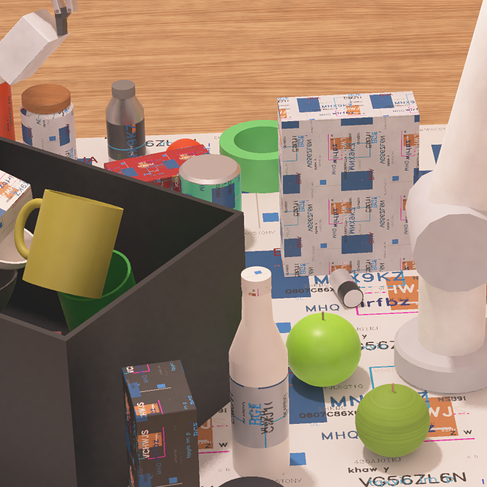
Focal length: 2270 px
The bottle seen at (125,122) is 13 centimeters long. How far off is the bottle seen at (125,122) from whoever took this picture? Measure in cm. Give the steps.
Actual size = 13.0 cm (from the question)
Endpoints: (122, 79), (127, 157)
Apparent size = sqrt((127 - 122)^2 + (157 - 79)^2) = 78 px
Depth = focal length * actual size / apparent size = 2270 * 13.0 / 78 = 378.3 cm
